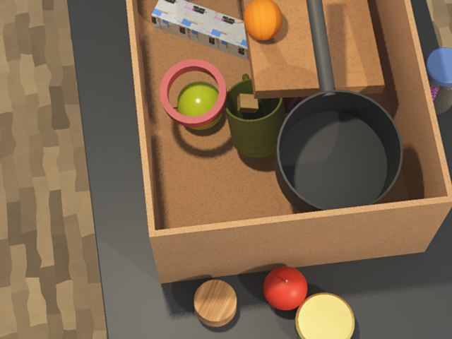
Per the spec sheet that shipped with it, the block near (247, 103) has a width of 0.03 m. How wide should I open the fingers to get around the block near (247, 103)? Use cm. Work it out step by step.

Real size = 3.0 cm (your figure)
So the width is 3.0 cm.
